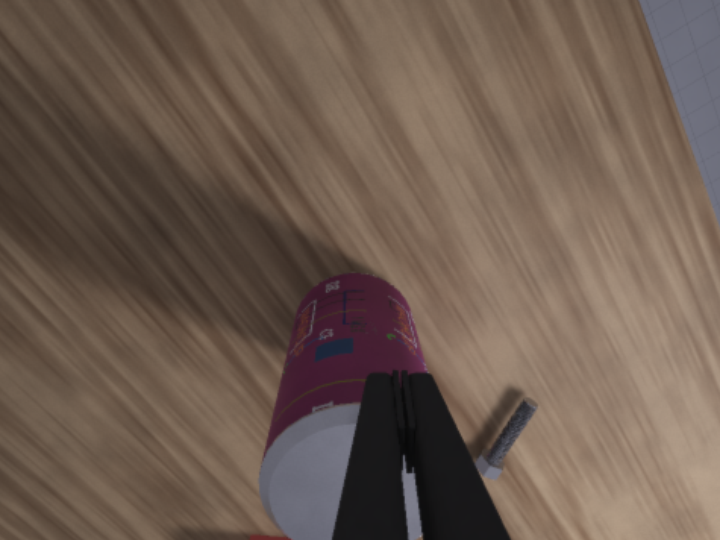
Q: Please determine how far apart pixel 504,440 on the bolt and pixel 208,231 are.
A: about 0.211 metres
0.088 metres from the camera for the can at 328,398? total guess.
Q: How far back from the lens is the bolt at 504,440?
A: about 0.291 metres
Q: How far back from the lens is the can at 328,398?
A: about 0.156 metres
